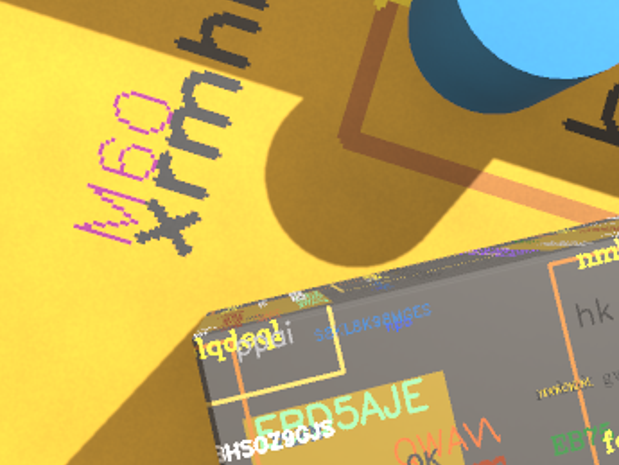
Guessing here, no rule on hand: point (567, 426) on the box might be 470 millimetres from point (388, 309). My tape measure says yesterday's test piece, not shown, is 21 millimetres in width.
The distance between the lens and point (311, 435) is 107 millimetres.
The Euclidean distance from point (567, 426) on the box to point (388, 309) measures 29 millimetres.
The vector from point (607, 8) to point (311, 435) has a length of 75 millimetres.
